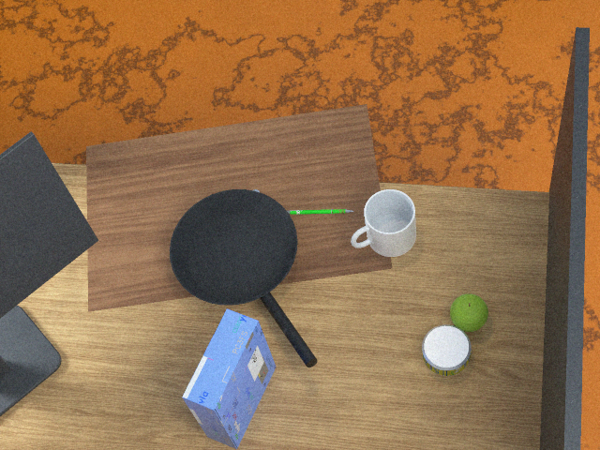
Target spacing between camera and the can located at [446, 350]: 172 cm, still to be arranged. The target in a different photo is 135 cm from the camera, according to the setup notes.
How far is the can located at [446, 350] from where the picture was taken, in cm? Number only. 193
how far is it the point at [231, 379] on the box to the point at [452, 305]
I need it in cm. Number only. 43
